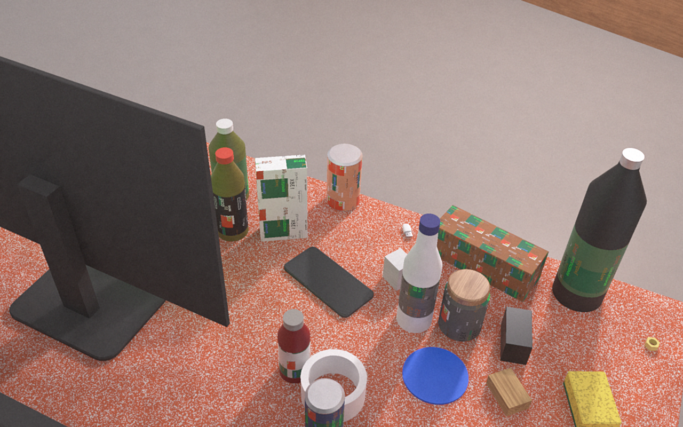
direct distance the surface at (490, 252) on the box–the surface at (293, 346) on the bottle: 393 millimeters
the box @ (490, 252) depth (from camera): 1192 millimeters
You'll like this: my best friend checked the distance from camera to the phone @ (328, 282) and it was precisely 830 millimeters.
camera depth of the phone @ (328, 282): 830 millimeters
